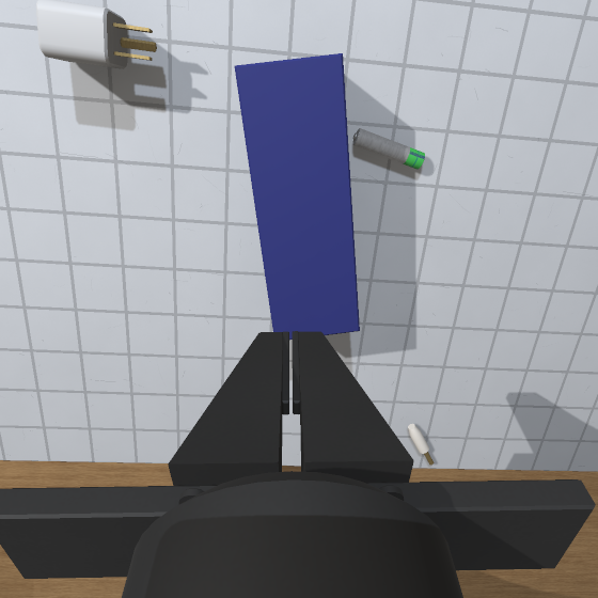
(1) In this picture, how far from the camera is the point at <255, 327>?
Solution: 12.9 inches.
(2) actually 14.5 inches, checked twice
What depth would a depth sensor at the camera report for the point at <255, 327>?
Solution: 14.5 inches.
